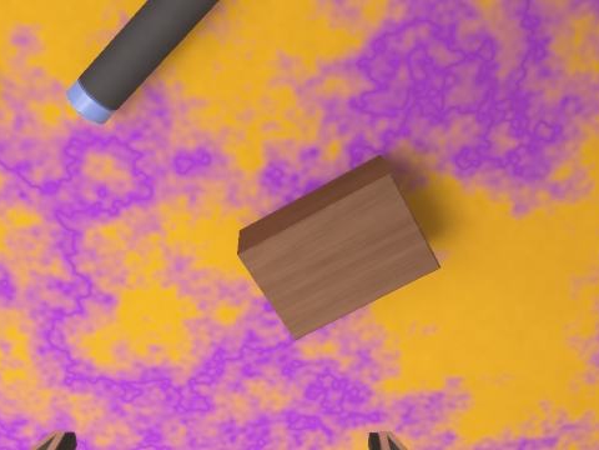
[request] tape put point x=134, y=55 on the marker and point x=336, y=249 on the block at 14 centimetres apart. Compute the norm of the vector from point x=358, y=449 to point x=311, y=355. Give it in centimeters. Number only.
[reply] 8.5
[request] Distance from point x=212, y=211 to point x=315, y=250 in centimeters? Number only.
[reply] 6.6
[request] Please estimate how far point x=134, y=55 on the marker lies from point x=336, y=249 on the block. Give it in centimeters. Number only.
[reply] 14
